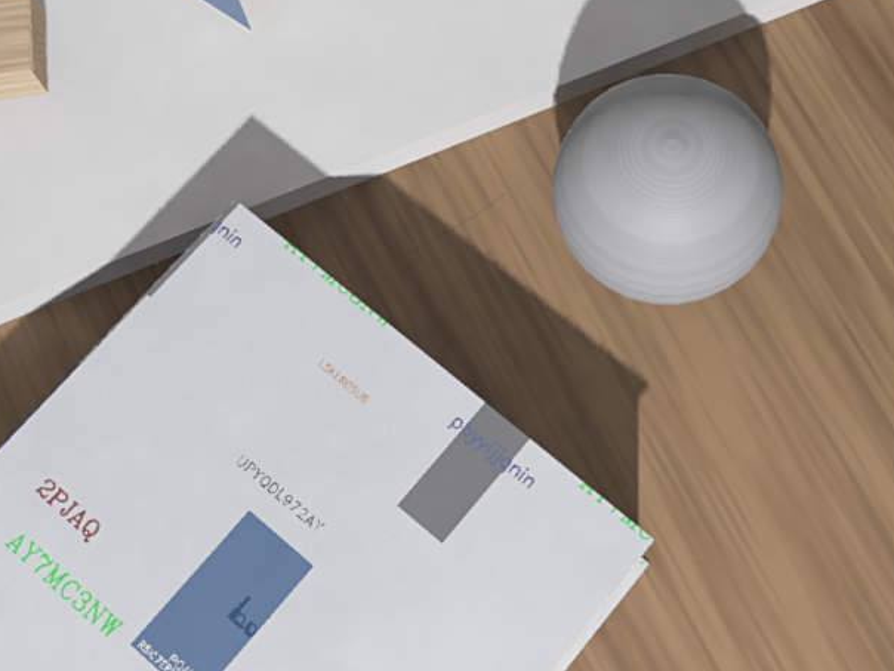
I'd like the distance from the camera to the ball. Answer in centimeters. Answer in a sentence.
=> I'd estimate 39.5 cm.
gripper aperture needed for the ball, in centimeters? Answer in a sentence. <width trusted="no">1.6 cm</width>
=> It's about 5.5 cm across.
